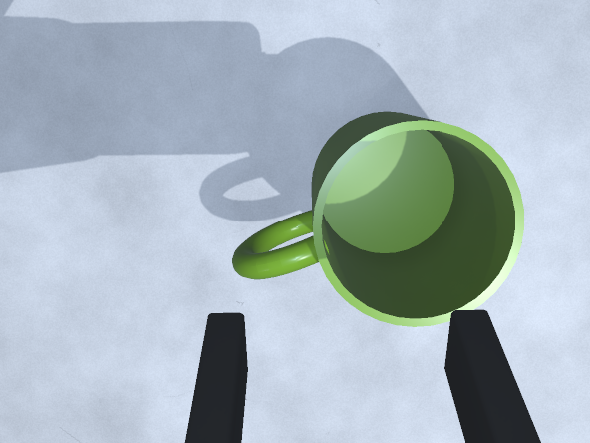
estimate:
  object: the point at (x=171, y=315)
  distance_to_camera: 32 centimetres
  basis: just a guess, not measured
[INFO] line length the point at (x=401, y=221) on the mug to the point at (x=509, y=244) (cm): 10
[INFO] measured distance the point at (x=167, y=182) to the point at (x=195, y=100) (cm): 4
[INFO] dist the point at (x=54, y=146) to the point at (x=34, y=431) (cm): 15
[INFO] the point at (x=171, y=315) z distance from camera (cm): 34
